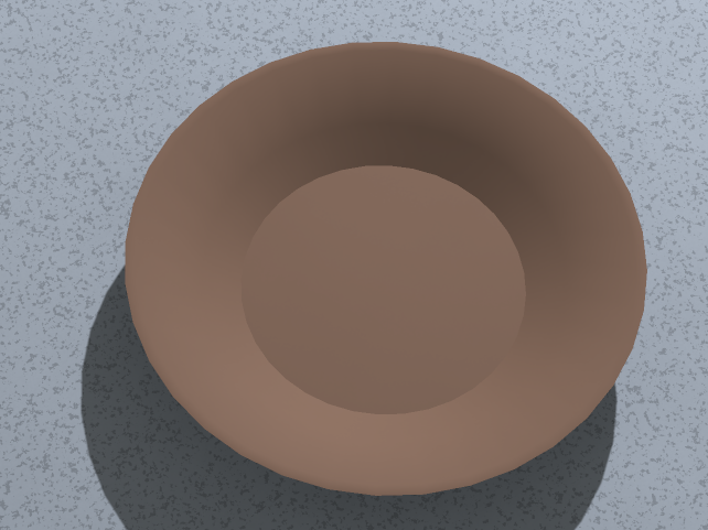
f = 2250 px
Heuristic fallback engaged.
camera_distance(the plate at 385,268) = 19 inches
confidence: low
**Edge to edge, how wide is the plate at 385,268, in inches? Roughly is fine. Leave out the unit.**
6

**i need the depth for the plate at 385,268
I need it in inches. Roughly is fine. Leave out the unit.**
25

